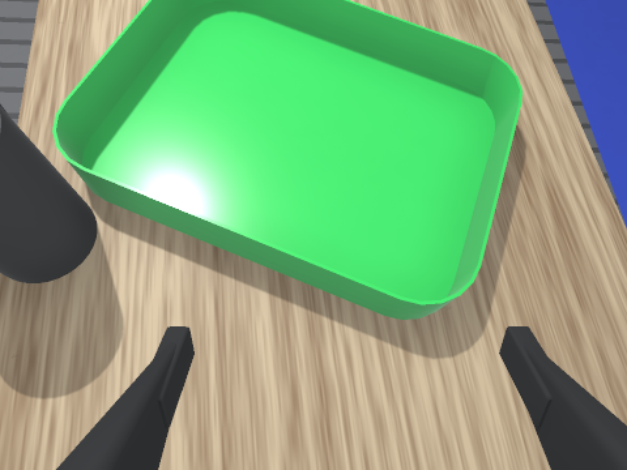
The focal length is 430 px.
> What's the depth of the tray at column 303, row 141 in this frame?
Roughly 0.329 metres.
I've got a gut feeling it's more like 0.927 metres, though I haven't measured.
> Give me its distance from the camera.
Depth: 0.329 metres.
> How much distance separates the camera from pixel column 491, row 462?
I'd estimate 0.253 metres.
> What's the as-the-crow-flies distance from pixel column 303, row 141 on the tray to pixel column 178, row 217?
~0.115 metres
